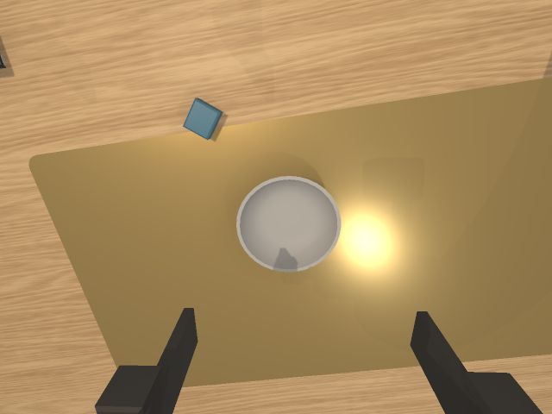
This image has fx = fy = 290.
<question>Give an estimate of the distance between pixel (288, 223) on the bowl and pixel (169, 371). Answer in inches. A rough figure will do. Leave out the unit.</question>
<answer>7</answer>
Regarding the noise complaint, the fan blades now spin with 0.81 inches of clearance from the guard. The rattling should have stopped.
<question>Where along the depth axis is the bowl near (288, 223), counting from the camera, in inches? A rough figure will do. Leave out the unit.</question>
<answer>11</answer>
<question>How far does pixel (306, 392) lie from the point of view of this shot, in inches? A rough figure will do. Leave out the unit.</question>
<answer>14</answer>
